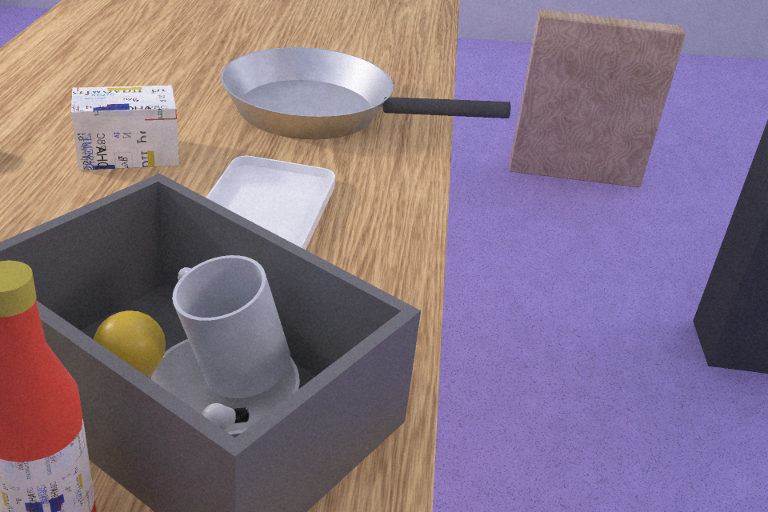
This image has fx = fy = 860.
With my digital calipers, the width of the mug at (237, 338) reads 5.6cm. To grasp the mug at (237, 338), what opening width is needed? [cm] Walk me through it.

Actual size ~ 5.6 cm (as stated)
No estimate is needed, so the answer is 5.6 cm.
